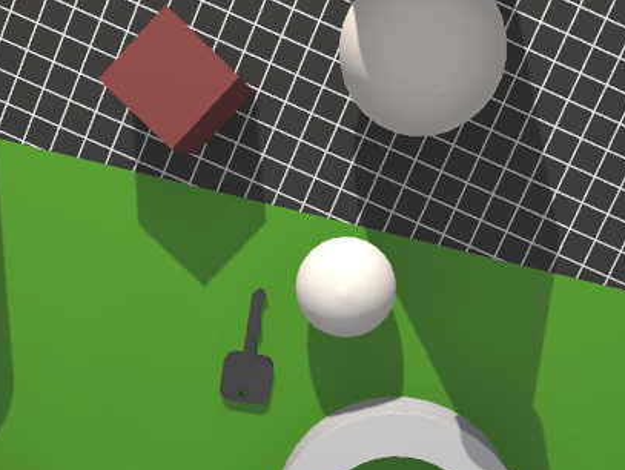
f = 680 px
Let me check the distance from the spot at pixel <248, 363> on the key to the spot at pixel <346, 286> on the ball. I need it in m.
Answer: Around 0.073 metres.
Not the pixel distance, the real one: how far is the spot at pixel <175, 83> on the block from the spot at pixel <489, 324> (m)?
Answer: Around 0.172 metres.
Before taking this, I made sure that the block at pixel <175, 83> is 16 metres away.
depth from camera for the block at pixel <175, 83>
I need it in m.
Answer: That 16 metres doesn't fit this picture. I'd estimate 0.271 metres.
